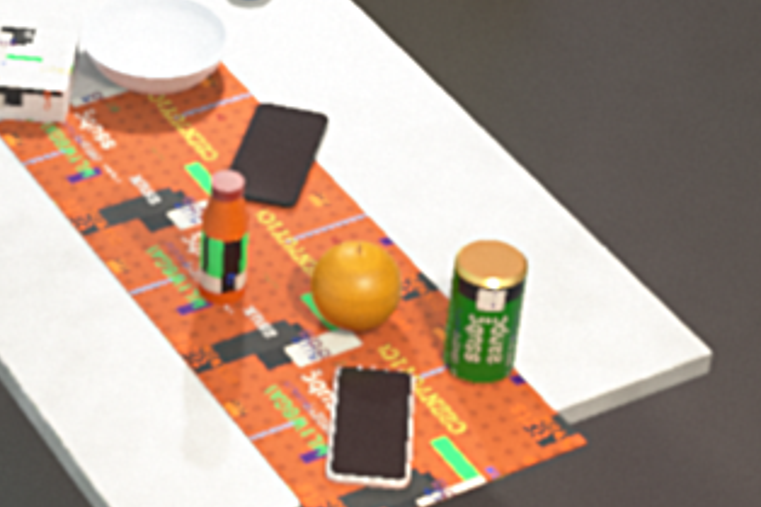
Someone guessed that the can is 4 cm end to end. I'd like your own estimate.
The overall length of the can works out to 13 cm.
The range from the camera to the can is 240 cm.
